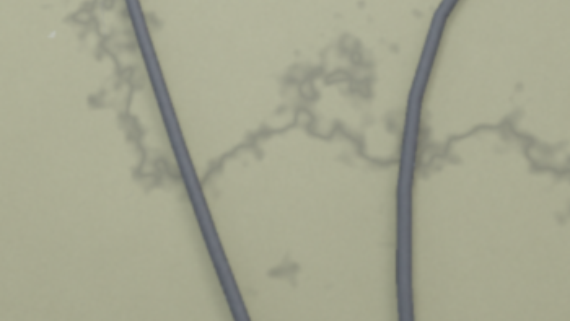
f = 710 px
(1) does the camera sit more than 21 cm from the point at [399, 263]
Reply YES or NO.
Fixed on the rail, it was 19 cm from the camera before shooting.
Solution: NO
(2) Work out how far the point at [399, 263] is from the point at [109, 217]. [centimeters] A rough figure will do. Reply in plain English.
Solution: 8 cm
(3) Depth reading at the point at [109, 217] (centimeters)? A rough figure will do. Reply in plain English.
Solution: The depth is 20 cm.
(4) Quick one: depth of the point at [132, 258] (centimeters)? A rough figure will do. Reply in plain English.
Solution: 20 cm.
